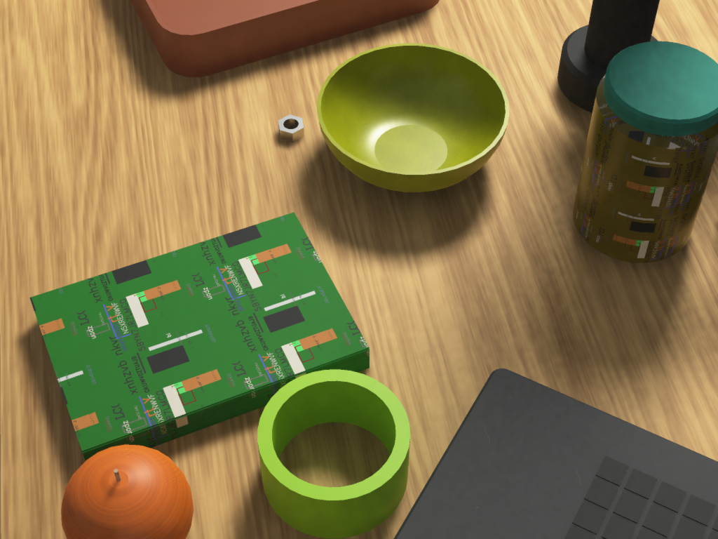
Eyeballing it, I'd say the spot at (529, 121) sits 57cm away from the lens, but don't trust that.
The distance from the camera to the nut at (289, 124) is 97.4cm.
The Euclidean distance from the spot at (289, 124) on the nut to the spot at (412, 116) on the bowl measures 10cm.
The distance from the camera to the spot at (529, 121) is 98.2cm.
